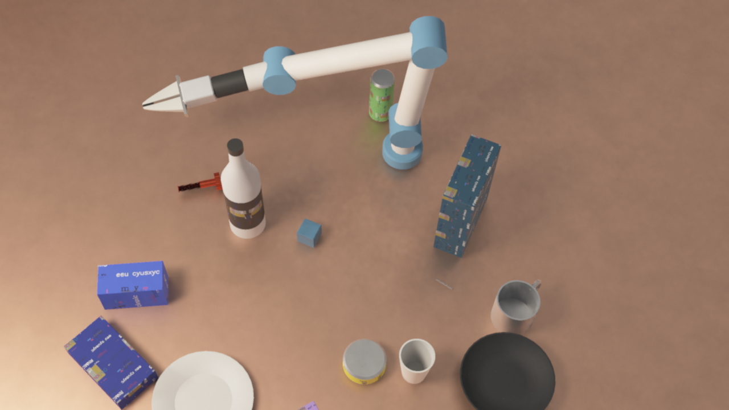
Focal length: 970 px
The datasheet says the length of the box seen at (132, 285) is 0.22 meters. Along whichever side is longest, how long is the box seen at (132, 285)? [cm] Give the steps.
True size ≈ 22.0 cm (given)
So the length is 22.0 cm.
